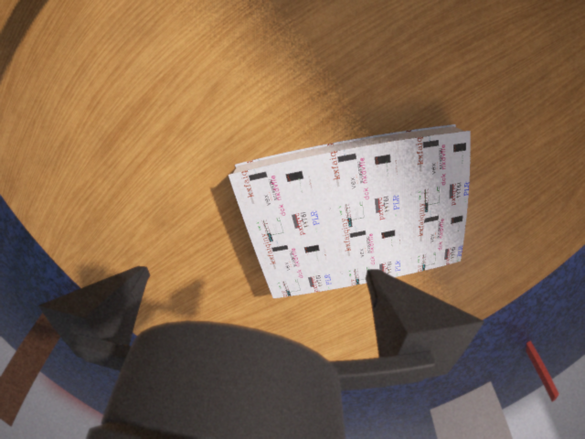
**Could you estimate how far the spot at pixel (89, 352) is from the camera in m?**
0.072 meters.

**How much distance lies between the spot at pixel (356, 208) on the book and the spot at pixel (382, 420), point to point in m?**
2.785 meters.

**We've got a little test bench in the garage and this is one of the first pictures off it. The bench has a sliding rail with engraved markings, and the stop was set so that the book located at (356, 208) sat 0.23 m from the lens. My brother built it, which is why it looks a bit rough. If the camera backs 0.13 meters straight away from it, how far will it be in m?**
0.36 meters.

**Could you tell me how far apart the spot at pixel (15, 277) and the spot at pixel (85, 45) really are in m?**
2.285 meters.

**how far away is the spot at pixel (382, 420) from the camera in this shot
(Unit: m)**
2.105 meters.

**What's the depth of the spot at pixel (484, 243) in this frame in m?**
0.28 meters.

